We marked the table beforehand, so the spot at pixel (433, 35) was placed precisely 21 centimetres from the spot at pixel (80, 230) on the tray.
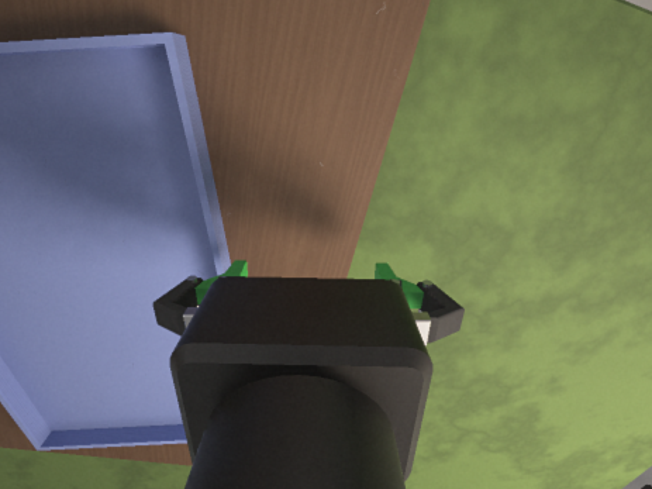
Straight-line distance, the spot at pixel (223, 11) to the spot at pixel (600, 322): 30 centimetres.
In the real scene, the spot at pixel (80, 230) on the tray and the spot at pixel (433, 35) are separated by 21 centimetres, point to point.
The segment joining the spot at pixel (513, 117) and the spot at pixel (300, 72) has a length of 11 centimetres.
